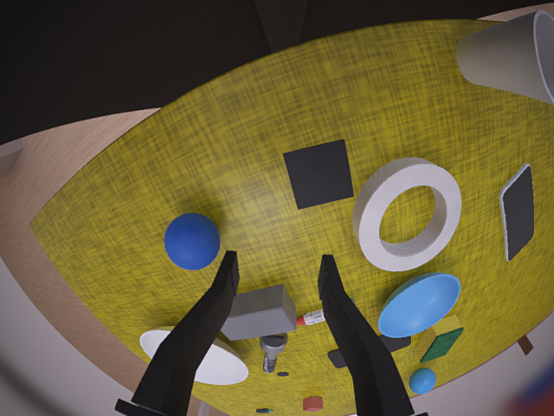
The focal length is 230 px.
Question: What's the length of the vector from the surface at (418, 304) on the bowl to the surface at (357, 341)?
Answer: Around 0.258 m.

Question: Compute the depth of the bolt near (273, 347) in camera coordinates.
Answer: 0.257 m, roughly.

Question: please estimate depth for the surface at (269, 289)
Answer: Depth: 0.251 m.

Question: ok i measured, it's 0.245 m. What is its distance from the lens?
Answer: It's 0.245 m, as stated.

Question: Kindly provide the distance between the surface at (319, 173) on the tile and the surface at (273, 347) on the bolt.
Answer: Straight line: 0.214 m.

